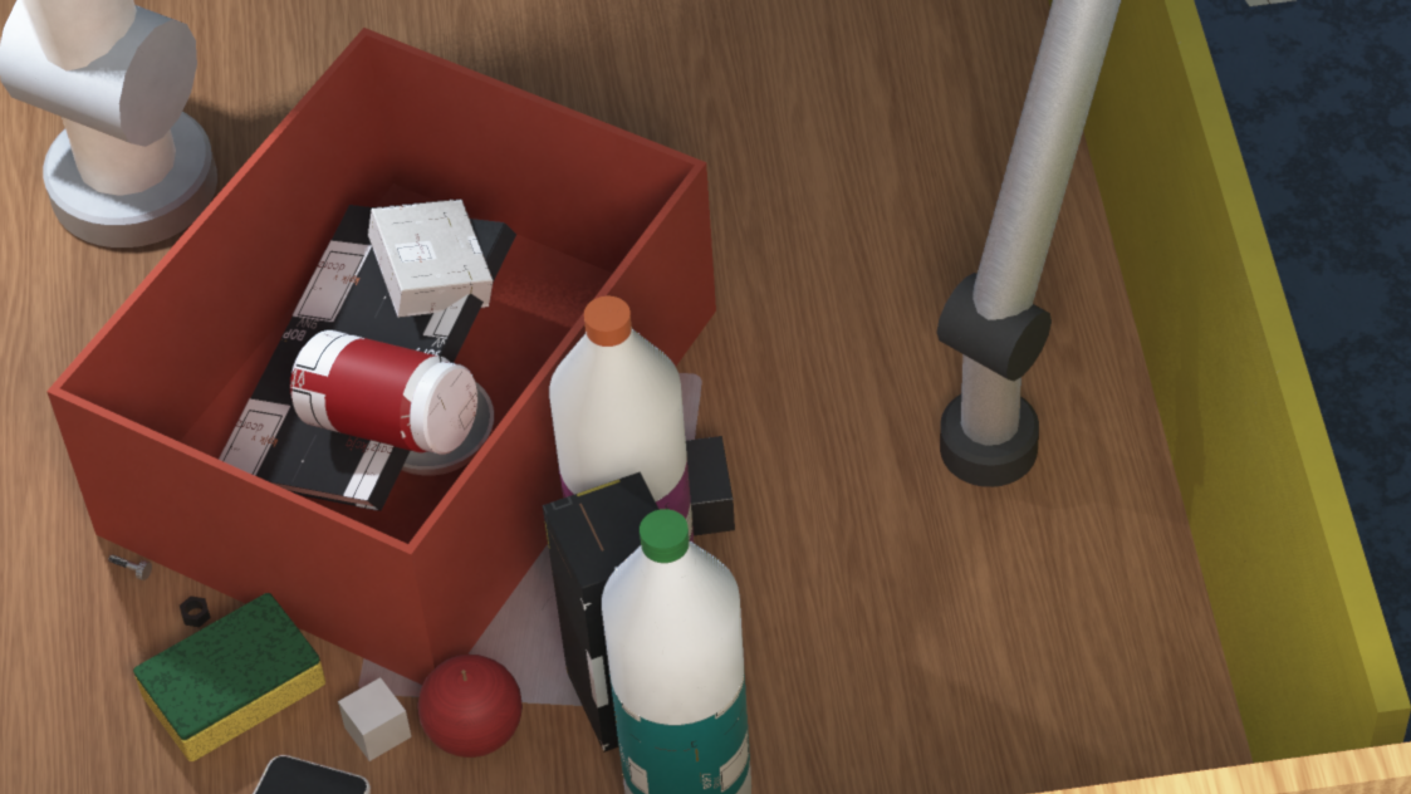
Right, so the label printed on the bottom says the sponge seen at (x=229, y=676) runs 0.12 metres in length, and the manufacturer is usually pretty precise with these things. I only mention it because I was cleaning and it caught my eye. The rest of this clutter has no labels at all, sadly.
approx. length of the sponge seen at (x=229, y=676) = 0.12 metres
